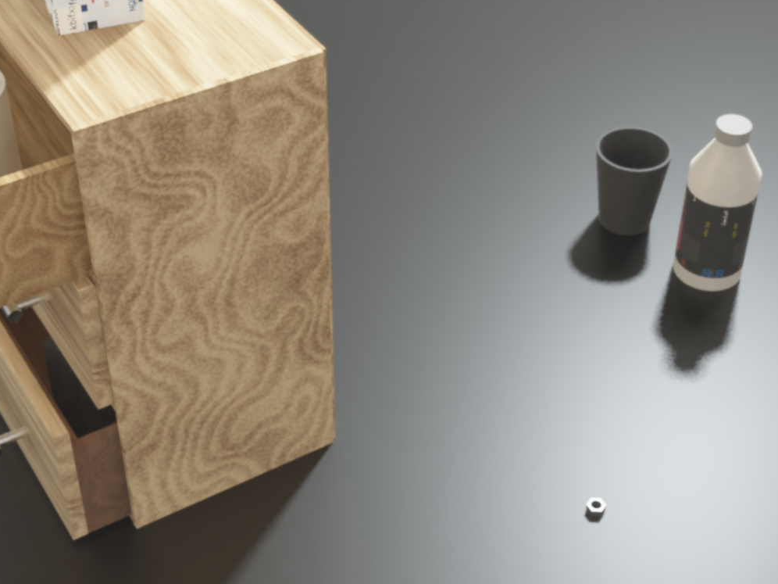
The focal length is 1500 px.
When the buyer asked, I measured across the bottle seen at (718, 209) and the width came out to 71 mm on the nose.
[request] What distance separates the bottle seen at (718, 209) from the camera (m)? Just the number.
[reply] 1.516
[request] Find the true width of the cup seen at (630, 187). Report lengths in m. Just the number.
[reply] 0.07
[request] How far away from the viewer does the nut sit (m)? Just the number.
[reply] 1.357
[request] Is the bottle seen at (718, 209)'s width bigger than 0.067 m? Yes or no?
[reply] Yes
